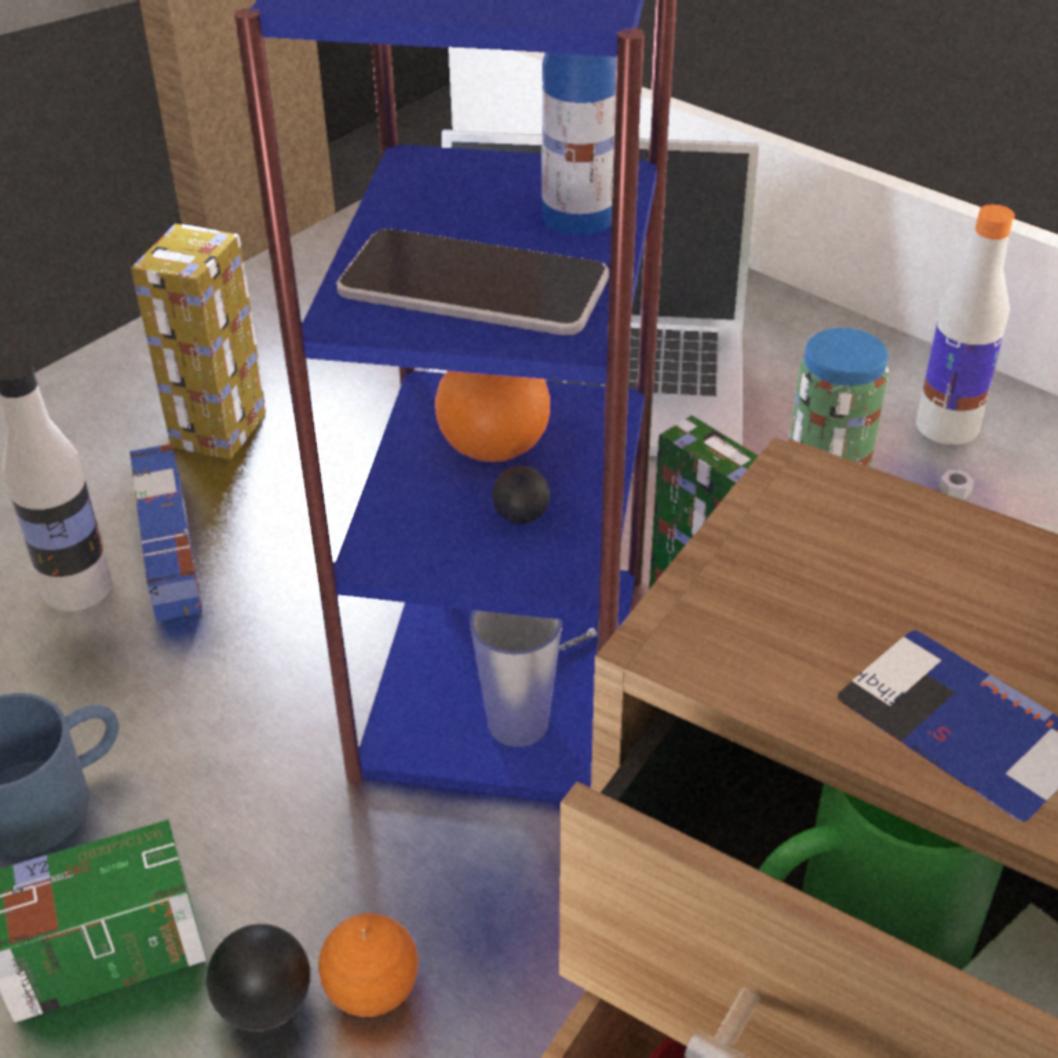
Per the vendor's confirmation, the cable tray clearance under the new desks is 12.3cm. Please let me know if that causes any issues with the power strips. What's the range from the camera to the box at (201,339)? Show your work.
Actual size ~ 21.8 cm
Edge pixels: (180, 225), (218, 456)
Size in pixels = sqrt((218 - 180)**2 + (456 - 225)**2) = 234 px
Focal length ~ 1460 px
Distance from the camera = focal length * actual size / size in pixels = 1460 * 21.8 / 234 = 136.0 cm
